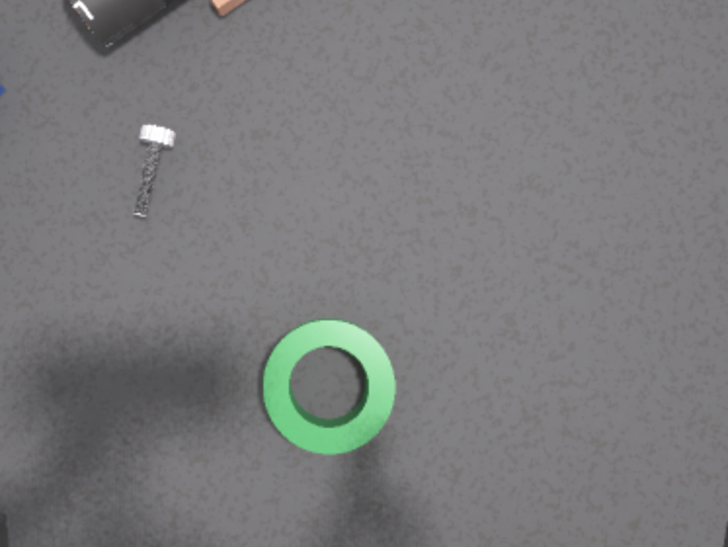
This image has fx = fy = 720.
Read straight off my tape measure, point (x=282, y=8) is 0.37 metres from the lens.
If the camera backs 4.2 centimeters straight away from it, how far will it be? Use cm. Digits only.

41.2

